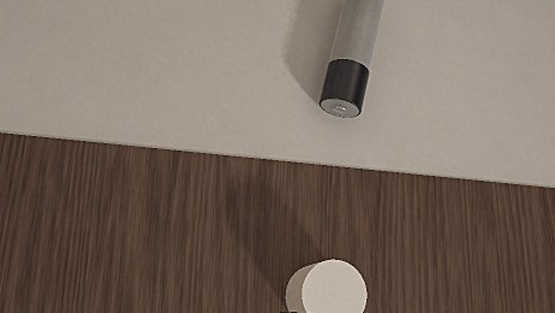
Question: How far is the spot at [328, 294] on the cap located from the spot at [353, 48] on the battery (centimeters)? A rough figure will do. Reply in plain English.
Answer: About 12 cm.

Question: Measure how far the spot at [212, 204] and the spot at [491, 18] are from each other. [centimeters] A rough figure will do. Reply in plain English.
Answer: Just about 20 cm.

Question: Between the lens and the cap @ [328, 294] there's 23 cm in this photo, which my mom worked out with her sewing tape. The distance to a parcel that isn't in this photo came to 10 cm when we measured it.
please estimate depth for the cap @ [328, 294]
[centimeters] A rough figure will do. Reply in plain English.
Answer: That's 23 cm.

